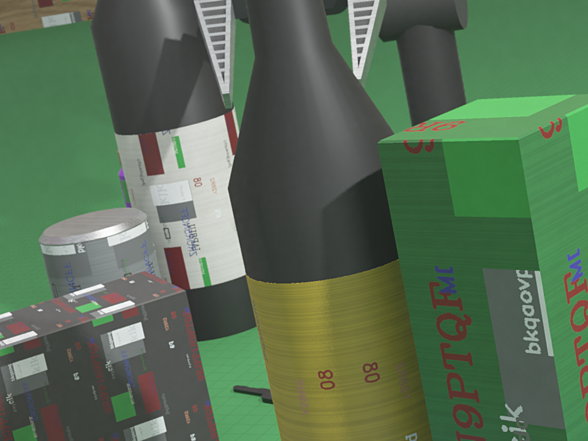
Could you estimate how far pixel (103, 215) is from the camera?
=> That's 96.1 cm.
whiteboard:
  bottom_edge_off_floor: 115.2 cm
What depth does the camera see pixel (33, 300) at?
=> Looks like 122.3 cm.
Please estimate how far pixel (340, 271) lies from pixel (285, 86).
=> 7.6 cm
